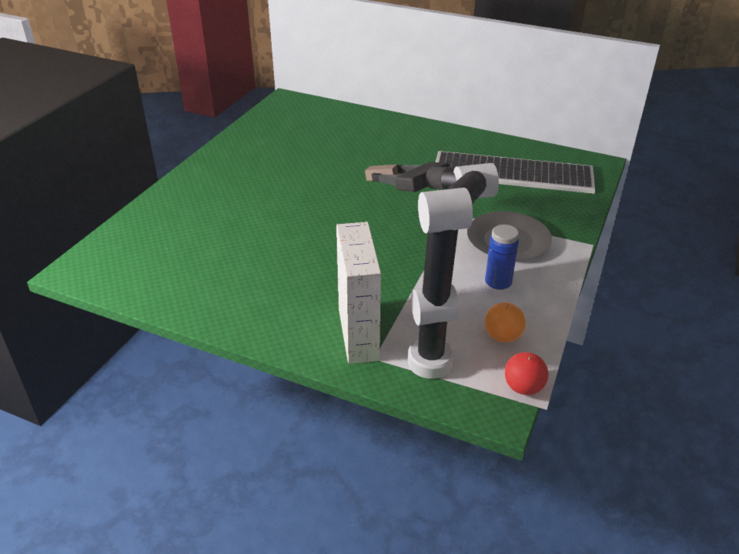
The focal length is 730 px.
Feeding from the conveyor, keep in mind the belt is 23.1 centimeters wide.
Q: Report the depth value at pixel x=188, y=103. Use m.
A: approximately 3.93 meters
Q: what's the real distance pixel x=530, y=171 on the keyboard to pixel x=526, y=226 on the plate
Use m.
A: approximately 0.26 meters
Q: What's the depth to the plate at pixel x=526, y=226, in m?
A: approximately 1.82 meters
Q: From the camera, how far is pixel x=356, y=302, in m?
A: approximately 1.36 meters
